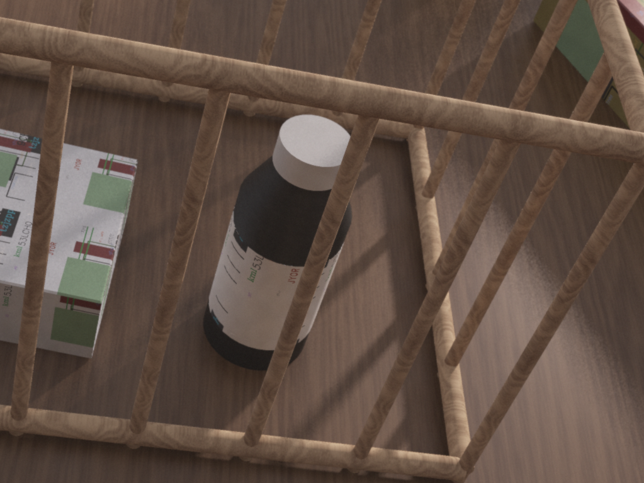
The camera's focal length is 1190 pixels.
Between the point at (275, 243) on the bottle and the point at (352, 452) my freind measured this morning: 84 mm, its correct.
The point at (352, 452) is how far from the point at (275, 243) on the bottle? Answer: 84 mm
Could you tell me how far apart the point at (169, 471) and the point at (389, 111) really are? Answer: 174 mm
